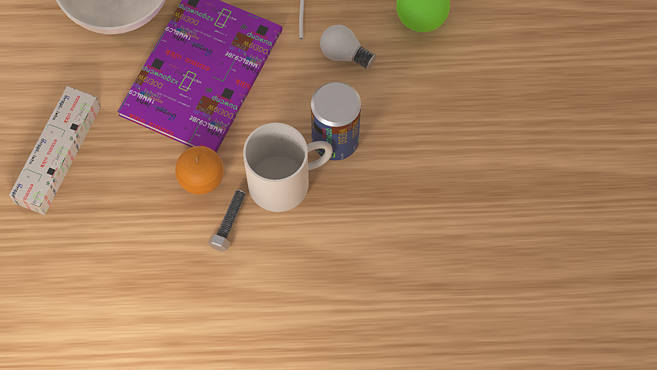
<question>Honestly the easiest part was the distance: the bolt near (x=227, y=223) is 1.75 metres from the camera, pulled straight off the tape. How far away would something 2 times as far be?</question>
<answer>3.5 metres</answer>
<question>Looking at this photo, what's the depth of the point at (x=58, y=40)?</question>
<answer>1.88 metres</answer>
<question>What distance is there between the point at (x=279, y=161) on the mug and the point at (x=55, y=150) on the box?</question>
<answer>0.32 metres</answer>
